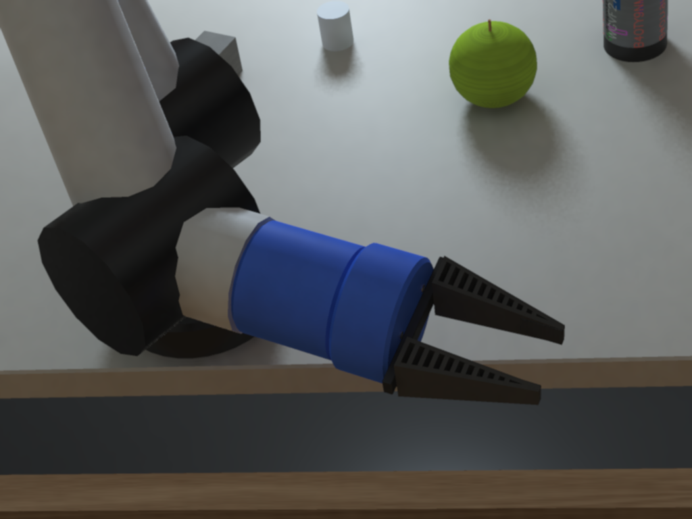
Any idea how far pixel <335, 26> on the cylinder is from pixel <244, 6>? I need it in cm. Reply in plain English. Straight line: 13.3 centimeters.
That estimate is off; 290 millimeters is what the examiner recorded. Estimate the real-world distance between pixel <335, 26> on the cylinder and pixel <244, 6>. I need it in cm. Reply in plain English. 29 centimeters
